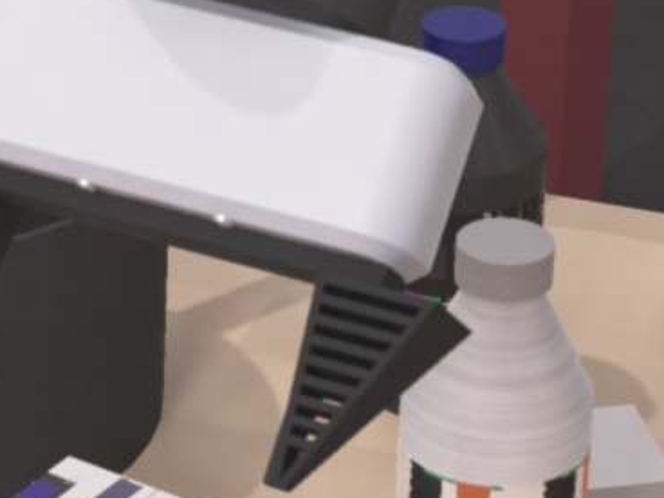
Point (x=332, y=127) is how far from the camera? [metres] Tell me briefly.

0.775m from the camera.

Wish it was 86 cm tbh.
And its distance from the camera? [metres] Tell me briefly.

0.775m from the camera.

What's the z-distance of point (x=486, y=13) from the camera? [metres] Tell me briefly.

About 1.28m from the camera.

